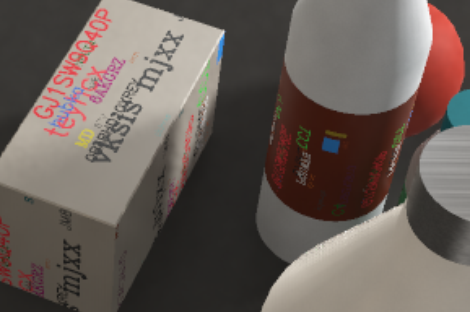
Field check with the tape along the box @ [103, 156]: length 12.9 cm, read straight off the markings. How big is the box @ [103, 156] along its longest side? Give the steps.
Real size ≈ 12.9 cm (given)
There's nothing to calculate: the length is 12.9 cm.
